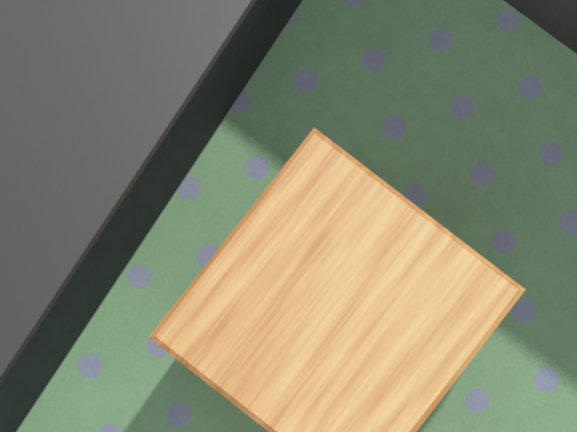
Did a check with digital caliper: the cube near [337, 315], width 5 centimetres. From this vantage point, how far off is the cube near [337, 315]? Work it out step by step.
Real span ≈ 5.0 cm, as given
Edge pixels: (232, 232), (442, 396)
Span in the image = sqrt((442 - 232)^2 + (396 - 232)^2) = 266 px
Focal length ≈ 1390 px
Distance from the camera = focal length * real span / span in the image = 1390 * 5.0 / 266 = 26.1 cm
